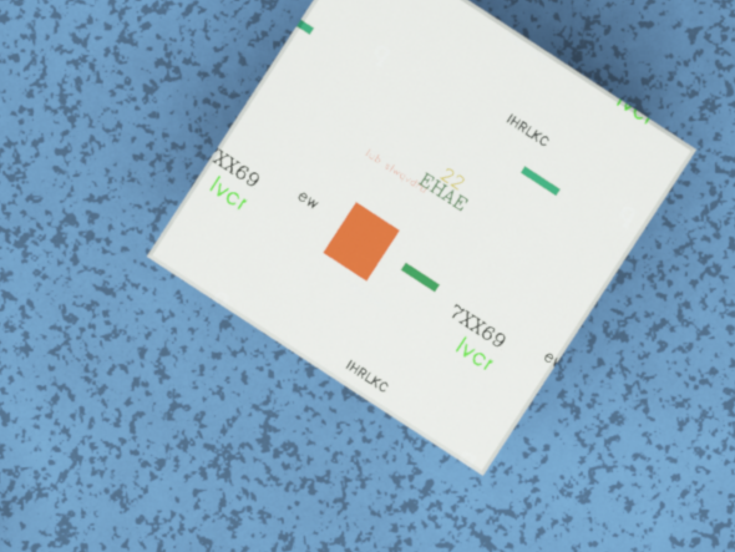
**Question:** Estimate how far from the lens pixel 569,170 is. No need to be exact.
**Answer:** 43 cm

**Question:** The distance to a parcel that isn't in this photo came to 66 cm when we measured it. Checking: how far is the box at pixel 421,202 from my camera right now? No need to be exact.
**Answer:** 43 cm

